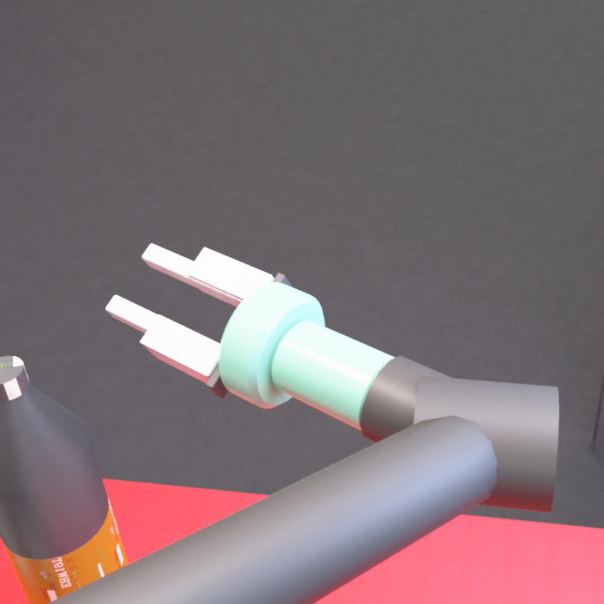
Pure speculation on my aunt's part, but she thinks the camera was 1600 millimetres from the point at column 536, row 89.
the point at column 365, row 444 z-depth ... 2161 millimetres
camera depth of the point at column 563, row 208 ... 2864 millimetres
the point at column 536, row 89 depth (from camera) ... 3506 millimetres
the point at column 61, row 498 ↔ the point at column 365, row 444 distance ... 1512 millimetres
